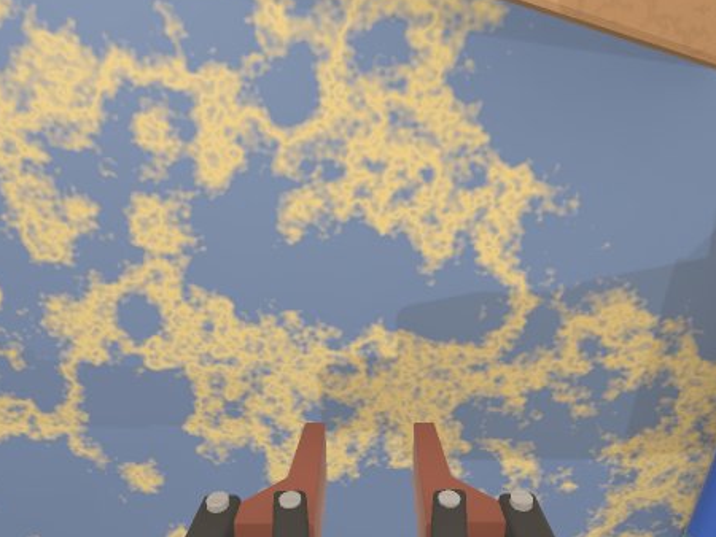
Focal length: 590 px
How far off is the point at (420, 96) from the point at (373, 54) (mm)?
~14 mm
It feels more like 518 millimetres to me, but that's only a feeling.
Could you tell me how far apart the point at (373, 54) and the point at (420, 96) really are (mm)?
~14 mm
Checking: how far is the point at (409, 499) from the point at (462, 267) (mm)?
~85 mm
